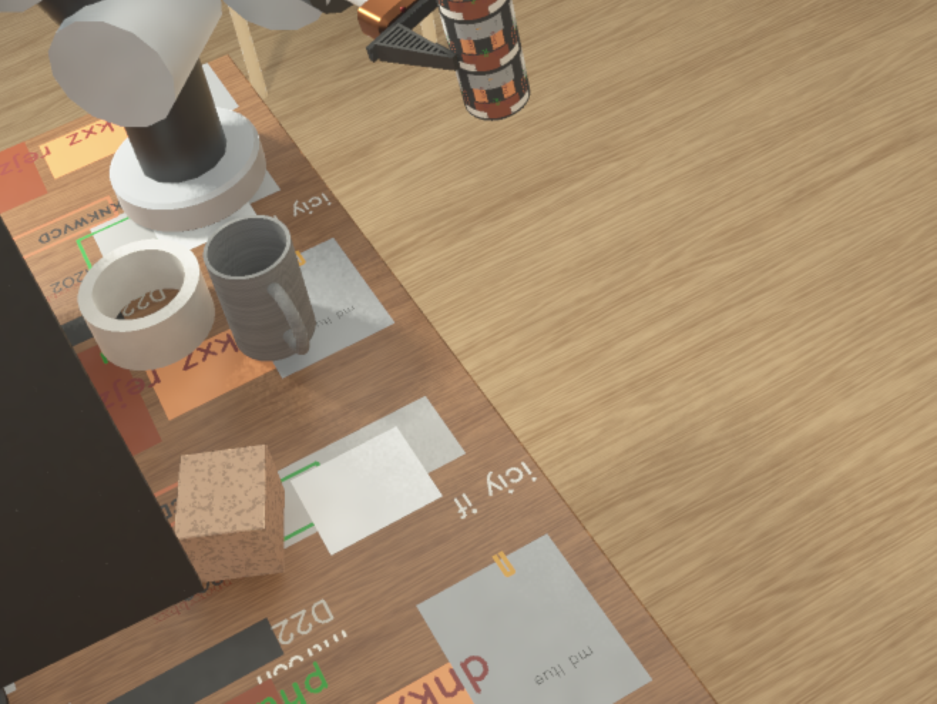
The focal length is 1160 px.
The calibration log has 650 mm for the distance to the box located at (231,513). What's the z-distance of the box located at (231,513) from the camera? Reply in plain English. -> The distance from the camera to the box located at (231,513) is 650 mm.
